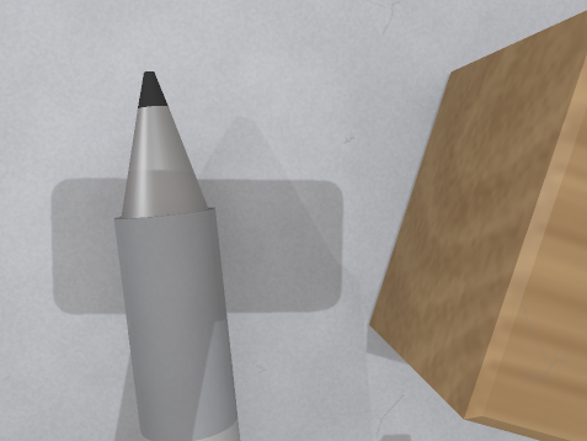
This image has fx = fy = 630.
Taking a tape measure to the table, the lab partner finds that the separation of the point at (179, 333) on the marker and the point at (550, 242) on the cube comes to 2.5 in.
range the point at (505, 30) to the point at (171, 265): 3.3 in
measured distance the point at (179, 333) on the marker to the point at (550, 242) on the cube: 2.5 in
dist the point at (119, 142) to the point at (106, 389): 2 in
